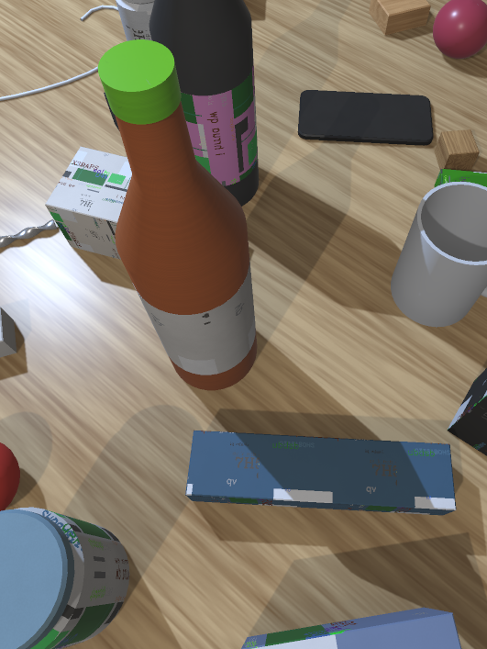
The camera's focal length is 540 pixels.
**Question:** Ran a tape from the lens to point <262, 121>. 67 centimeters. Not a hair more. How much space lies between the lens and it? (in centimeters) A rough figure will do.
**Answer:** The answer is 67 centimeters.

